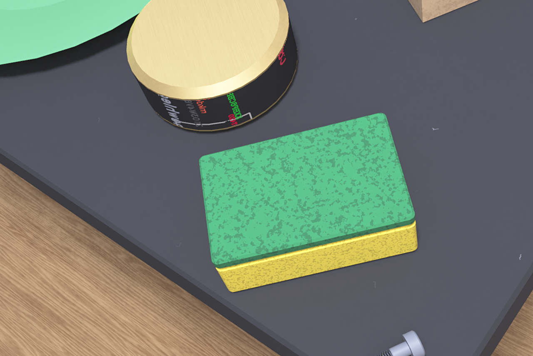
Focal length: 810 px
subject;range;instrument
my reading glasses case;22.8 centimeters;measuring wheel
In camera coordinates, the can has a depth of 39.4 centimeters.
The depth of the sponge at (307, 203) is 34.5 centimeters.
